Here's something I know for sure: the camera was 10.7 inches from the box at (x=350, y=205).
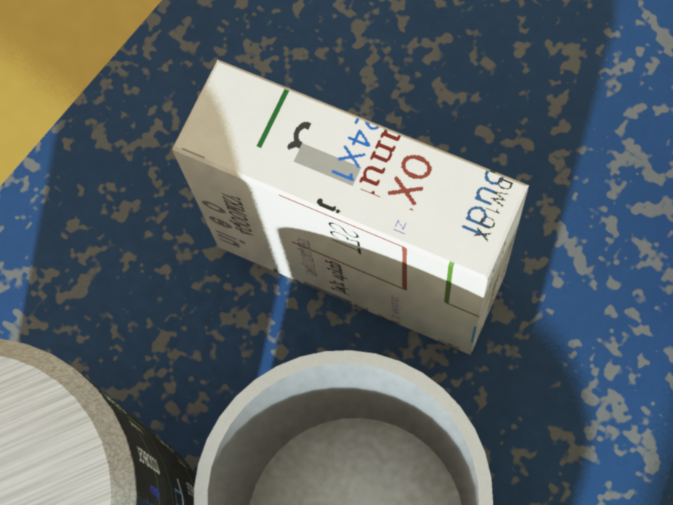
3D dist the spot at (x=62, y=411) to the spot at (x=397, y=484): 4.6 inches.
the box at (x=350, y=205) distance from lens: 10.7 inches.
